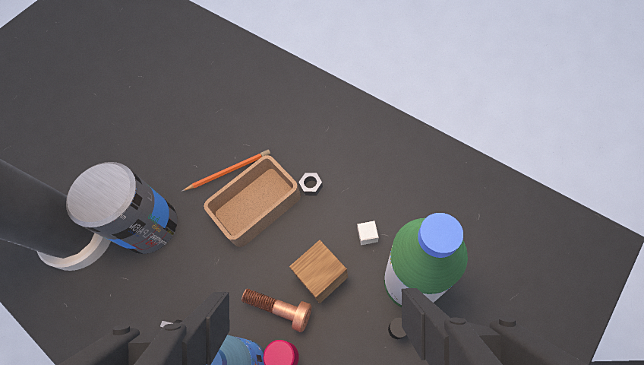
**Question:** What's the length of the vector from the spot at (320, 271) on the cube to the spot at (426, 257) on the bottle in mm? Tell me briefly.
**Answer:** Roughly 147 mm in a straight line.

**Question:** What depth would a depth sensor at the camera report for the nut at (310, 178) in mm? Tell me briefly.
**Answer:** Depth: 499 mm.

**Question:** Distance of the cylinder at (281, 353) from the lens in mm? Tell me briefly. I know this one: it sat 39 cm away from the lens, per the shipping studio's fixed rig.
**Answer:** The answer is 390 mm.

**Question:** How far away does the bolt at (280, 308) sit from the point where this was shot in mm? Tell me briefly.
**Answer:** Depth: 420 mm.

